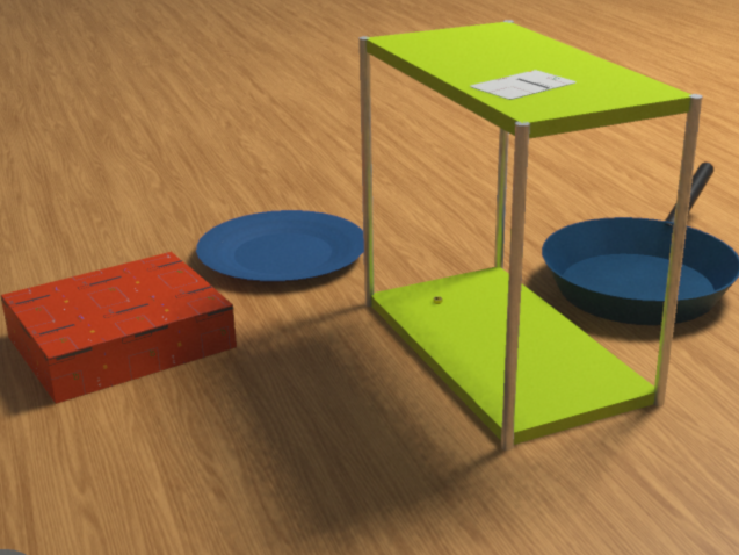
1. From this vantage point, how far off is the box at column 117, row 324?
44.8 inches.
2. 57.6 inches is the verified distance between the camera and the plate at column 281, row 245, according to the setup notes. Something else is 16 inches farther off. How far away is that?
73.6 inches.
